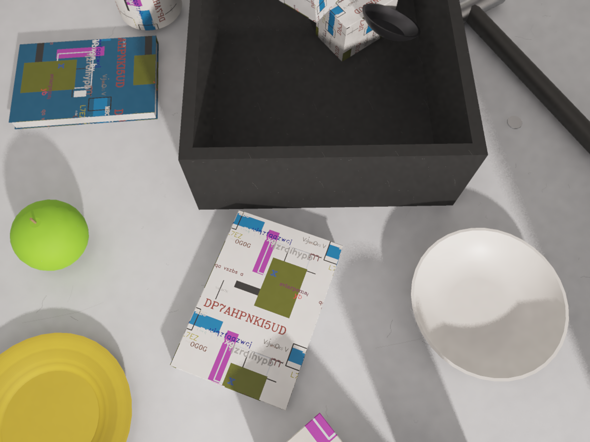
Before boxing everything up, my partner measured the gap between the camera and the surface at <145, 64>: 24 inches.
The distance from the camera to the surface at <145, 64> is 24 inches.
